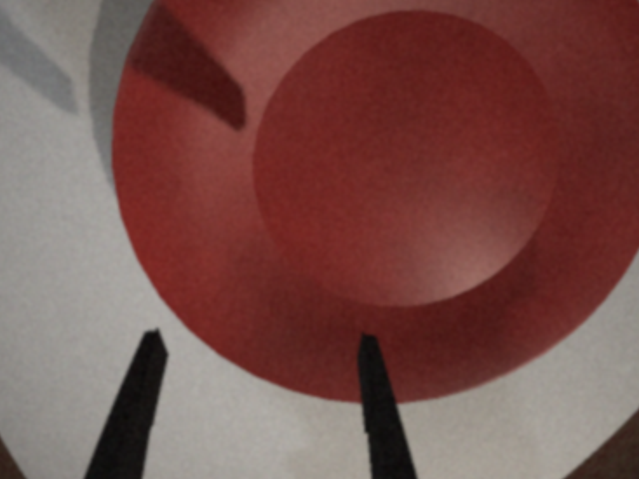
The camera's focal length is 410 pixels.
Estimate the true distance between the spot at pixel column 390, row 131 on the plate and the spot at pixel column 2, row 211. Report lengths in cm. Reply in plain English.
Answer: approx 18.2 cm
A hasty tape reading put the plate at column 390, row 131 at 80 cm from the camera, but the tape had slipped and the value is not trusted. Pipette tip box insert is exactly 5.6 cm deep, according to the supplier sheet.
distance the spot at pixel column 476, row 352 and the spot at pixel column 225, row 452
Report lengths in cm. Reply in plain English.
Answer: Approximately 18.3 cm.
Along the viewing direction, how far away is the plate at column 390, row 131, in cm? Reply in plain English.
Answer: Depth: 13.9 cm.
